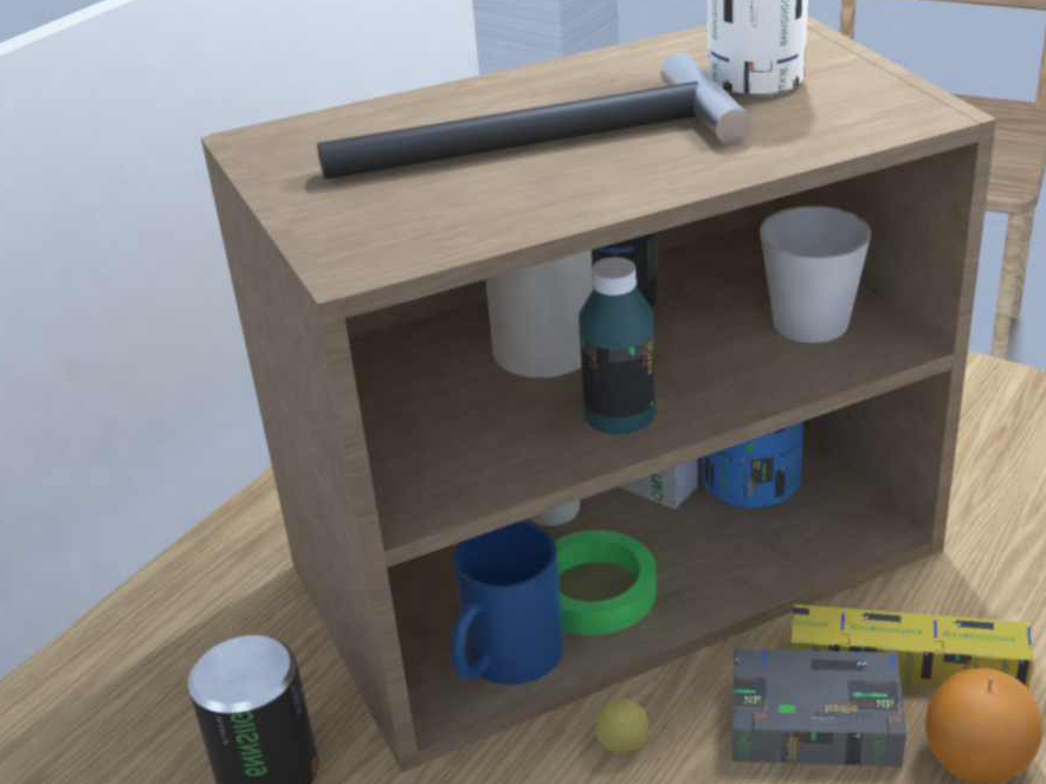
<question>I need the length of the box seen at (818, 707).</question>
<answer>12.4 cm</answer>
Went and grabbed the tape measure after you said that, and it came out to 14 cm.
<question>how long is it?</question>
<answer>14 cm</answer>
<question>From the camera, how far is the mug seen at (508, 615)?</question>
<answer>122.7 cm</answer>
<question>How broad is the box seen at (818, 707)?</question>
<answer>9.9 cm</answer>
